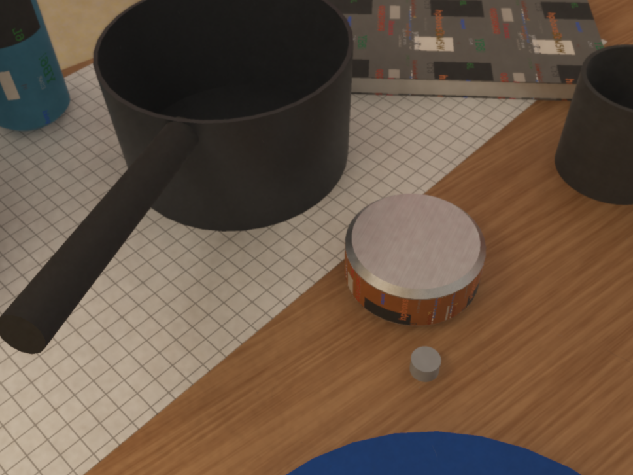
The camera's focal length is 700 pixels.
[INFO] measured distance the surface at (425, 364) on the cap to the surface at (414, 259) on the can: 6.1 cm
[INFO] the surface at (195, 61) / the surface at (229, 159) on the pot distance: 16.4 cm
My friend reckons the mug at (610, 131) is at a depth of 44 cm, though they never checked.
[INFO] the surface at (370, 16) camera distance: 62.2 cm
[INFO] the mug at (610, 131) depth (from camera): 44.8 cm
